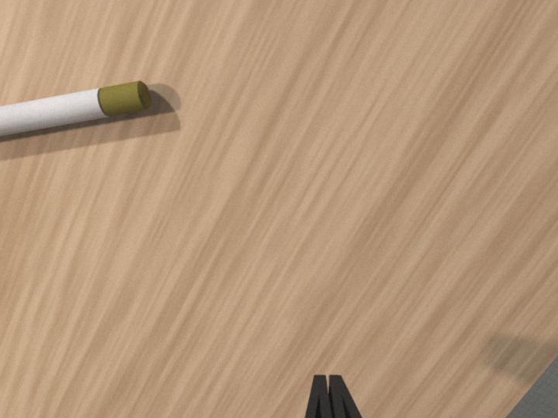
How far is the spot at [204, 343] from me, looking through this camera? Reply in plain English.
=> 171mm from the camera.
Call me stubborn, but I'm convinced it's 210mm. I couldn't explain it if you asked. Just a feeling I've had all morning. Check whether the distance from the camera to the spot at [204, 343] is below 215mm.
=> yep
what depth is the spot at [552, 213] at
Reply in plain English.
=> About 150mm from the camera.
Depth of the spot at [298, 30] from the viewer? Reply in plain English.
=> It's about 138mm away.
